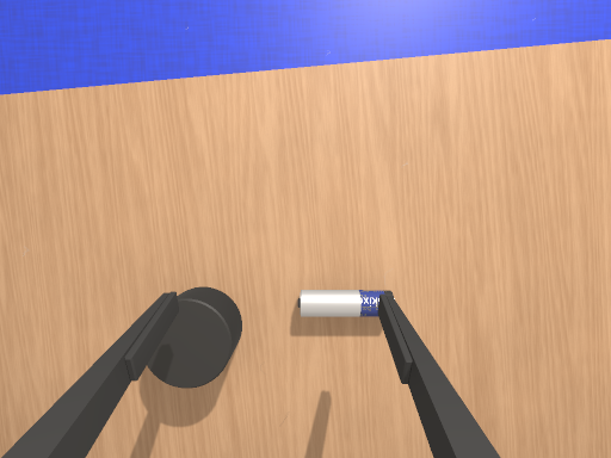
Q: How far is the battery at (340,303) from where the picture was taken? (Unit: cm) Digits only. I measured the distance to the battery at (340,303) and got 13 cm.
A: 13
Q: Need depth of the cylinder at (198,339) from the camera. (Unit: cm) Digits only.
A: 12
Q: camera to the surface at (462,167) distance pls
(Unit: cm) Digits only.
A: 13.9
